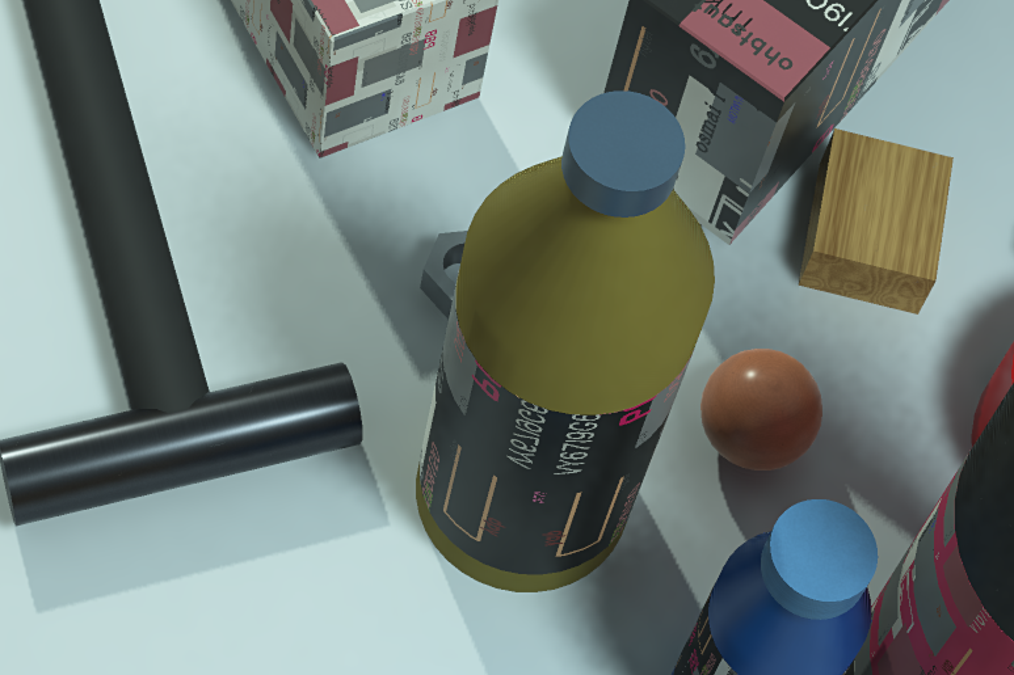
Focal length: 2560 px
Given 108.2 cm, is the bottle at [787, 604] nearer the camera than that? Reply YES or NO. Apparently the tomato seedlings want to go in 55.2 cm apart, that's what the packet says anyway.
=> YES.
